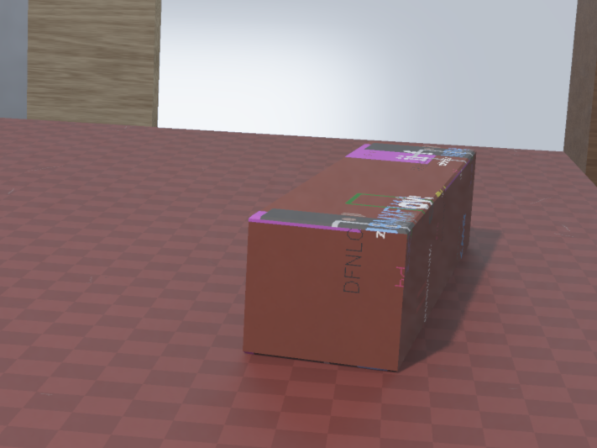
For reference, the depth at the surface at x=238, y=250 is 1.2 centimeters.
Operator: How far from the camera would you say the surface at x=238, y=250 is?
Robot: 1.2 centimeters can't be right. It looks like about 50.6 centimeters.
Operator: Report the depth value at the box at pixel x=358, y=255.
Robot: 35.7 centimeters
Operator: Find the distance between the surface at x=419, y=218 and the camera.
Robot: 37.6 centimeters
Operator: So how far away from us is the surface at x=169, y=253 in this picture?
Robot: 49.5 centimeters
